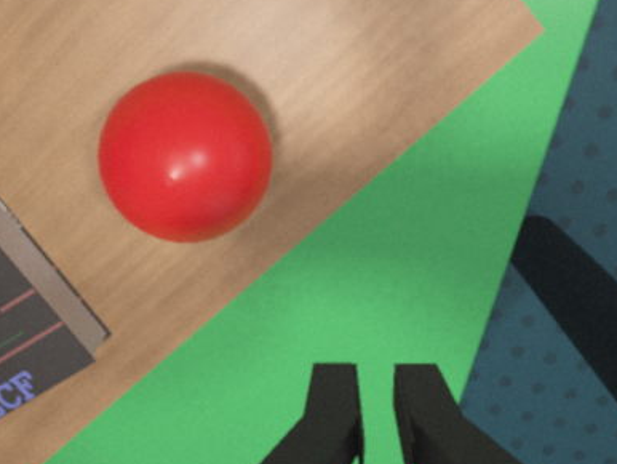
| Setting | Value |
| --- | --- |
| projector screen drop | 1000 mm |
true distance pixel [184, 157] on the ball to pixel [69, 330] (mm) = 116
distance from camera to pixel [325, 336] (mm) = 317
